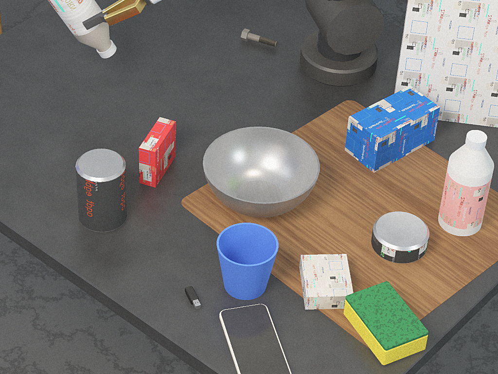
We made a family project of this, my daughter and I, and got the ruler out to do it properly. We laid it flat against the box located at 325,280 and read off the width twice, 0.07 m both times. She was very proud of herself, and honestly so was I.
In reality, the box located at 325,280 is 0.07 m wide.
